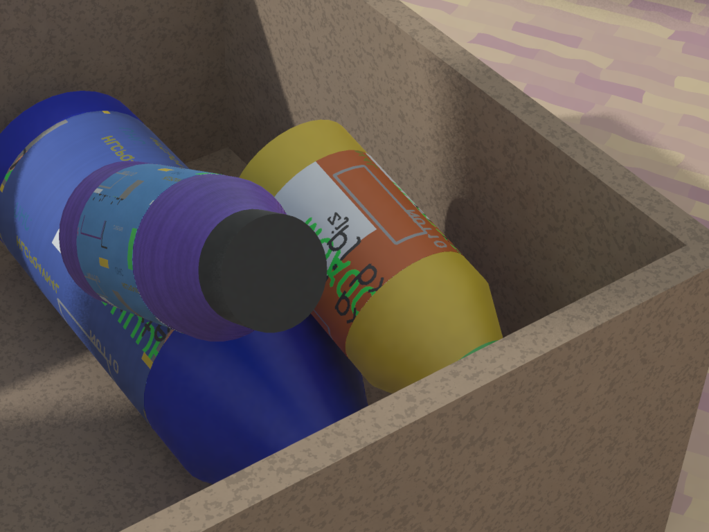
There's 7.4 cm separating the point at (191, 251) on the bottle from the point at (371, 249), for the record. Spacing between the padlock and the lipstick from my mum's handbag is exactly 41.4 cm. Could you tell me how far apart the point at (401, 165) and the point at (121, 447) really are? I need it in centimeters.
About 14.9 cm

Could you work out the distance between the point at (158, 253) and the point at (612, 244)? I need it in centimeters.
About 14.7 cm

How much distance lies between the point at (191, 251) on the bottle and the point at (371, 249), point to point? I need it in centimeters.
7.4 cm

